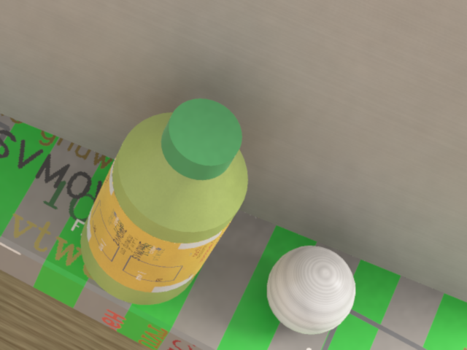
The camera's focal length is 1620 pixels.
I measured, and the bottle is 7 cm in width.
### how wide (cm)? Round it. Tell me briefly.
7 cm

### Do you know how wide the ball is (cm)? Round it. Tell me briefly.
5 cm

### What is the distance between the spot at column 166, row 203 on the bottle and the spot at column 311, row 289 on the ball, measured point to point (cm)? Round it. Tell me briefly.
I get 12 cm.

